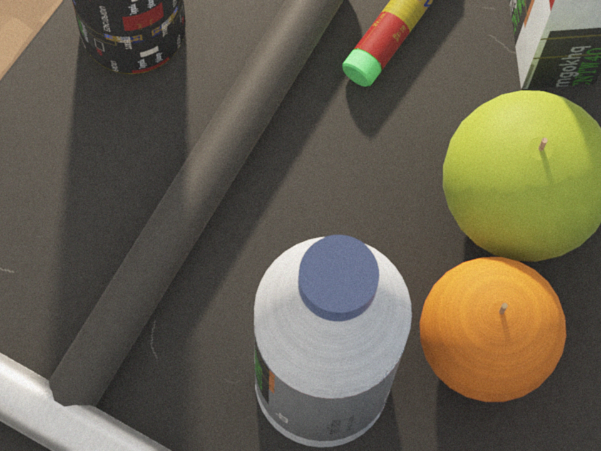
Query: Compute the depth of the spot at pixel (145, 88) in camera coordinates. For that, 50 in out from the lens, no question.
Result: The depth is 50 in.
